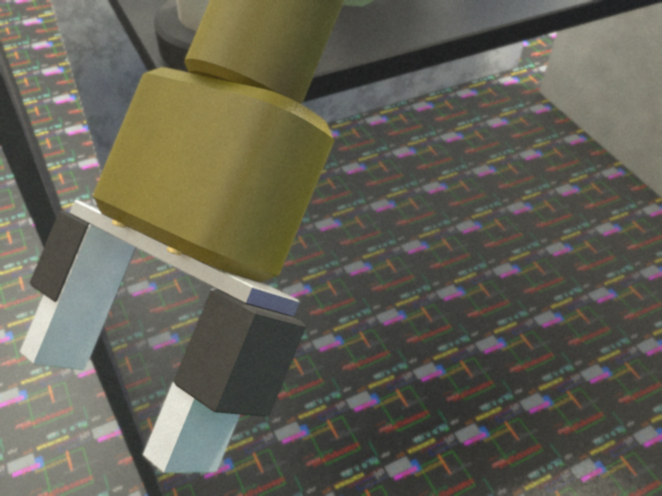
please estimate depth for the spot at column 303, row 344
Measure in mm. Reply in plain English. Roughly 1538 millimeters.
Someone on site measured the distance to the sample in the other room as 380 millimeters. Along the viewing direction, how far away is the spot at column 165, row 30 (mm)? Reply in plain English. It's 642 millimeters away.
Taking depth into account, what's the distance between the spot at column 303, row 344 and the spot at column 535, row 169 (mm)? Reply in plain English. About 872 millimeters.
